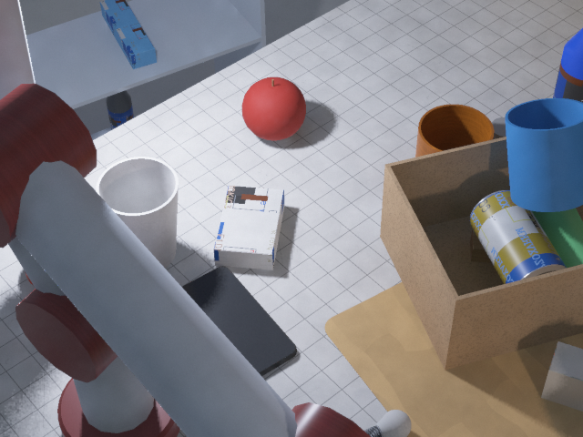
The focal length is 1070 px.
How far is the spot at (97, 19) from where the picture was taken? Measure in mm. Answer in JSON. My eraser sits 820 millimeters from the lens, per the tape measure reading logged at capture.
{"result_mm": 2167}
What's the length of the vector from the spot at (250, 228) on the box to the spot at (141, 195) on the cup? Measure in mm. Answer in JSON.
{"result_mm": 131}
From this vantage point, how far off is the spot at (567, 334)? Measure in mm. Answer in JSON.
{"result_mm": 1158}
